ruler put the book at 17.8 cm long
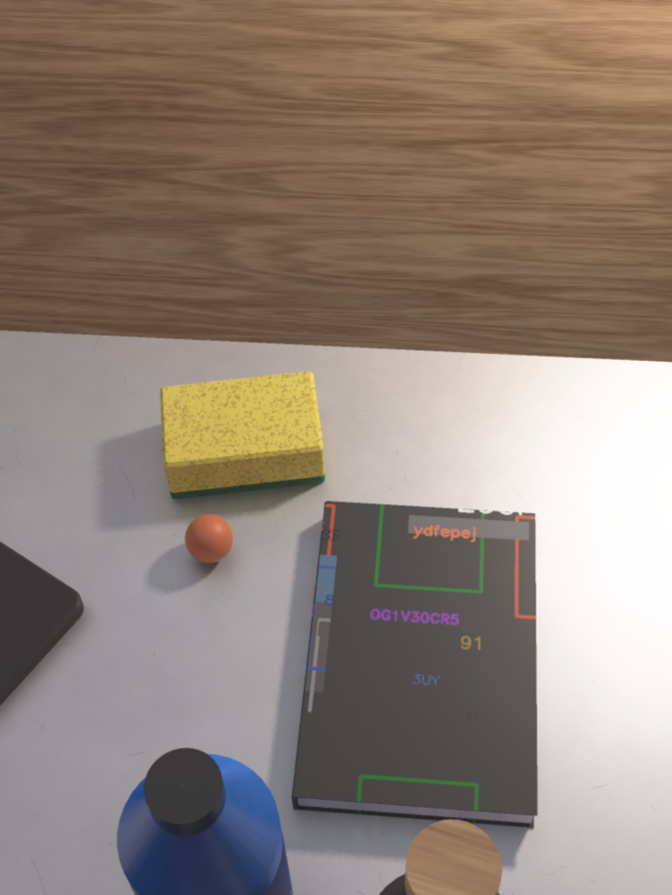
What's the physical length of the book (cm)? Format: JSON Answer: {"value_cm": 17.8}
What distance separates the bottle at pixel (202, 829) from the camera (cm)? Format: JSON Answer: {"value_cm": 47.4}
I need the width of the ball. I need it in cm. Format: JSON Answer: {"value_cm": 2.7}
